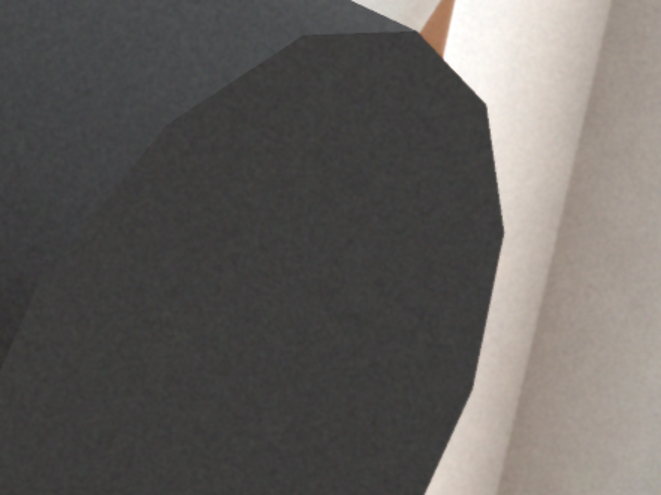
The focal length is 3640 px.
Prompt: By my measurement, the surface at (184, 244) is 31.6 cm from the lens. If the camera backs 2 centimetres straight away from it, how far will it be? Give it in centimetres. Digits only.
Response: 33.6

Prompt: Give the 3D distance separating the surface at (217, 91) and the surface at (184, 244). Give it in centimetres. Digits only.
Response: 1.4

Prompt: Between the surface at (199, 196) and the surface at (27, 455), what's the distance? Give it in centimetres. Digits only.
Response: 2.7

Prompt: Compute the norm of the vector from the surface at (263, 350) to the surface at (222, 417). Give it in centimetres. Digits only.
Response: 0.7

